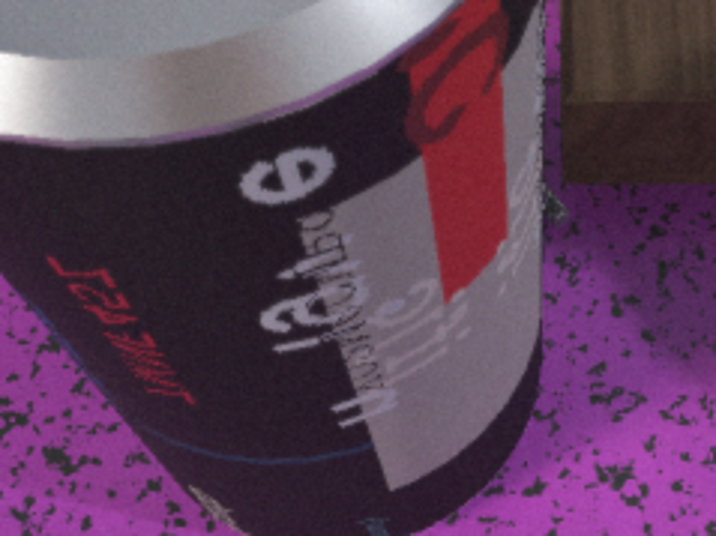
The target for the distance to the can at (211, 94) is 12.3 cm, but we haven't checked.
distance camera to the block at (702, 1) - 20.3 cm.
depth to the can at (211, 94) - 9.1 cm.
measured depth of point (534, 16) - 11.4 cm.
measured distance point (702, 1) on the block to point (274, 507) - 10.9 cm.
